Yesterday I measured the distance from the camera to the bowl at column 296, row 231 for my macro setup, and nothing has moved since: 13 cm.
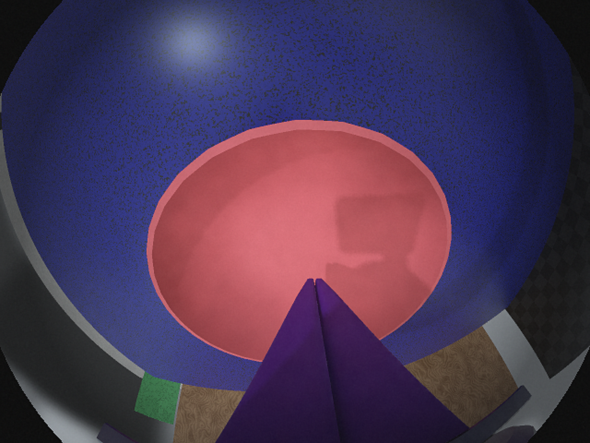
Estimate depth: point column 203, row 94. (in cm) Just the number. 8.9
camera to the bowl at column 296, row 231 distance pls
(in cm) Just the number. 13
